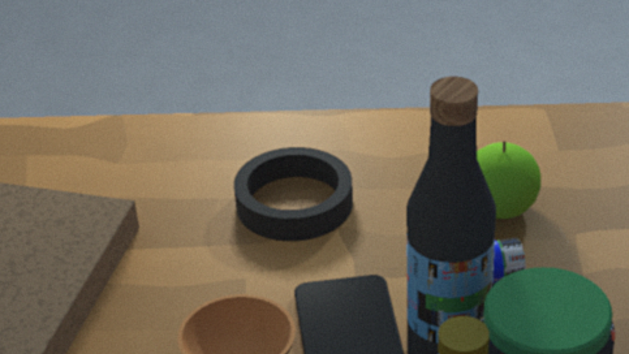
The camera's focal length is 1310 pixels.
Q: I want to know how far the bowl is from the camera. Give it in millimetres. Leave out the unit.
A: 974
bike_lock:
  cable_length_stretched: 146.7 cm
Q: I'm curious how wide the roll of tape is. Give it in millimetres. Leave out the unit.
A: 96
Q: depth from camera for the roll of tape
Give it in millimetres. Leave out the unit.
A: 1049
